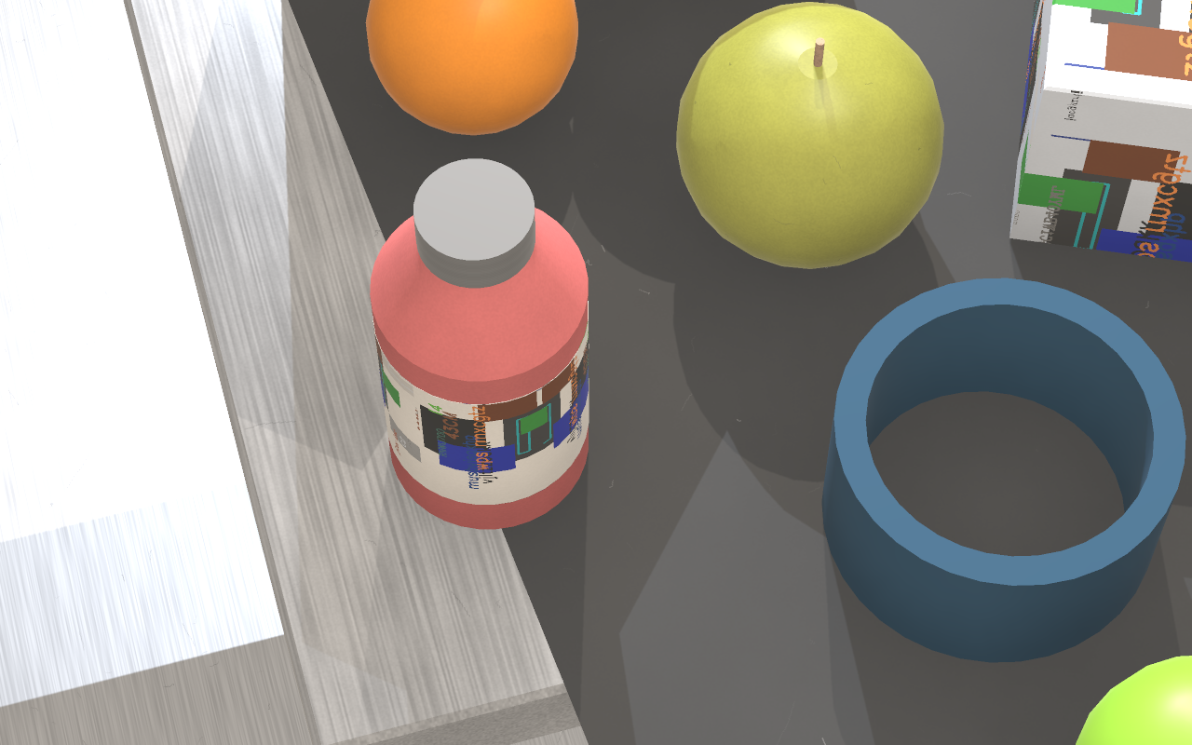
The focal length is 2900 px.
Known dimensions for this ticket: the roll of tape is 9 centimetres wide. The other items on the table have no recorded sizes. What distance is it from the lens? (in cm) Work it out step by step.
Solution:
Physical span ≈ 9.0 cm, as given
Opposite edges: (833, 424), (1166, 516)
Span in the image = sqrt((1166 - 833)^2 + (516 - 424)^2) = 345 px
Depth = focal length * physical span / span in the image = 2900 * 9.0 / 345 = 75.7 cm
